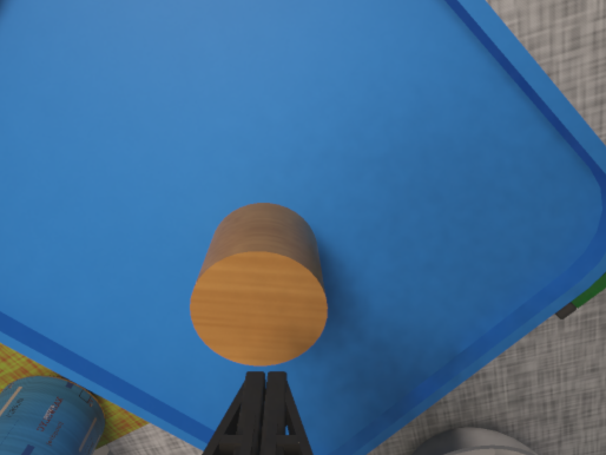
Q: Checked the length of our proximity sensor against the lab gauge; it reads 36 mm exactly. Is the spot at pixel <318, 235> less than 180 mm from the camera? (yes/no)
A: no
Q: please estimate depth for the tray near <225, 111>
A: 192 mm
